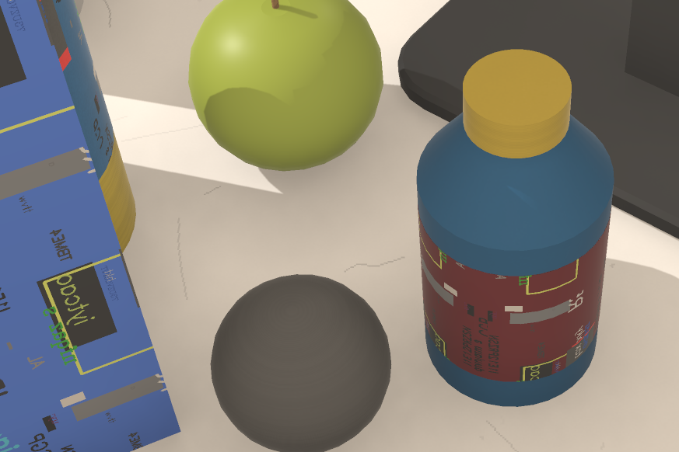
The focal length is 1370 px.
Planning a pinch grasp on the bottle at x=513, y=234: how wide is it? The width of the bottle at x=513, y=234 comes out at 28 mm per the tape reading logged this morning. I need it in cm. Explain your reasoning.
Actual size = 2.8 cm, as given
Answer: 2.8 cm
